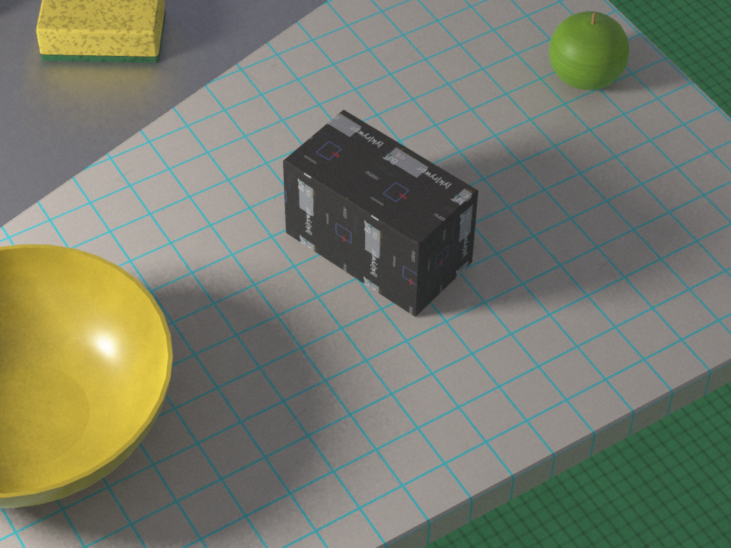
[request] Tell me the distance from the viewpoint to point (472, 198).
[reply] That's 117.4 centimeters.
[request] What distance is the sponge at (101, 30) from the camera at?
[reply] Depth: 133.5 centimeters.
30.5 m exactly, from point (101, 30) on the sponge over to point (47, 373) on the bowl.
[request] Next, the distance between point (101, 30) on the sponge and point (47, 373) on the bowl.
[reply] About 30.5 centimeters, going by the photo. Is 30.5 m a typo?
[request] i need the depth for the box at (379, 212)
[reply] 116.1 centimeters or so.
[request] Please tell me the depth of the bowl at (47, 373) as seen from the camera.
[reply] 116.5 centimeters, roughly.
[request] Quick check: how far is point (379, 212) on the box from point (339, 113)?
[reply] It comes to 9.5 centimeters.
